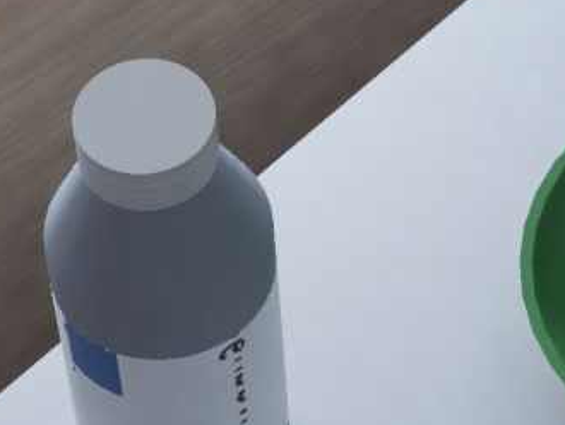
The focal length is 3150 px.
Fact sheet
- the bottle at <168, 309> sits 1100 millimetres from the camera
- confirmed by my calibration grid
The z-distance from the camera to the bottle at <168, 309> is 1100 millimetres.
